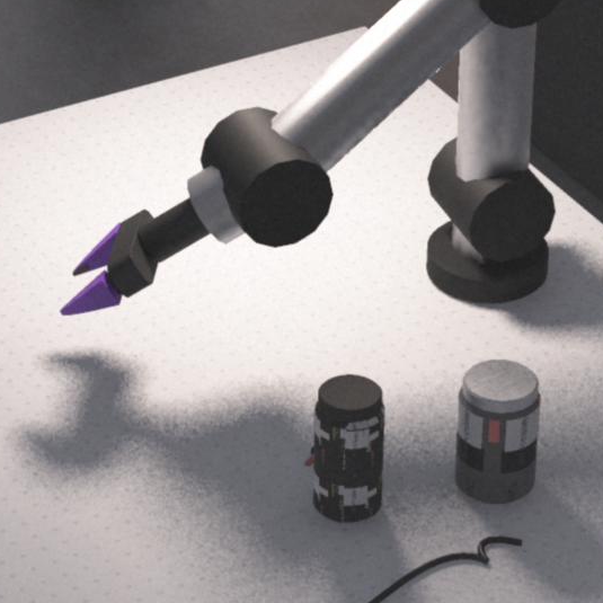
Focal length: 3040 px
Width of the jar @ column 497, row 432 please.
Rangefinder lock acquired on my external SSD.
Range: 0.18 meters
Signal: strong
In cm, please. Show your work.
Distance from the camera: about 292.9 cm
Opposite edges: (456, 428), (538, 434)
Apparent size = sqrt((538 - 456)^2 + (434 - 428)^2) = 82 px
True size = distance from the camera * apparent size / focal length = 292.9 * 82 / 3040 = 7.9 cm
